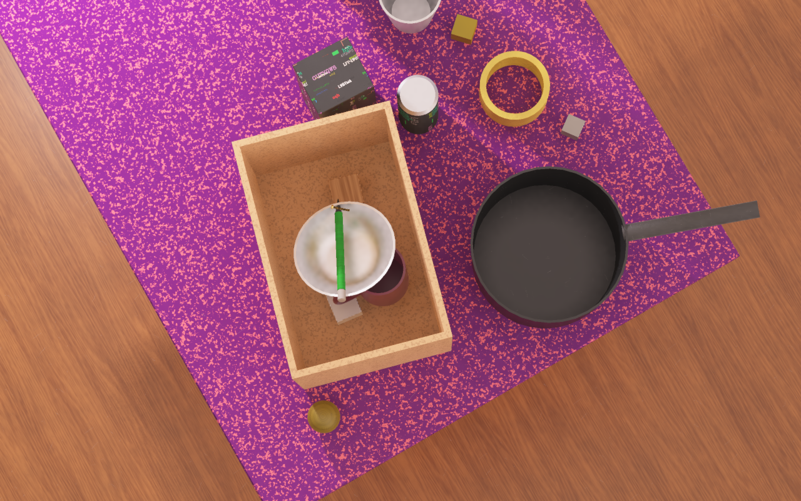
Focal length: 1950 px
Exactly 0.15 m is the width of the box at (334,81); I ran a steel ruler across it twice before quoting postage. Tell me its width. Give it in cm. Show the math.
True span ~ 15.0 cm, as given
So the width is 15.0 cm.
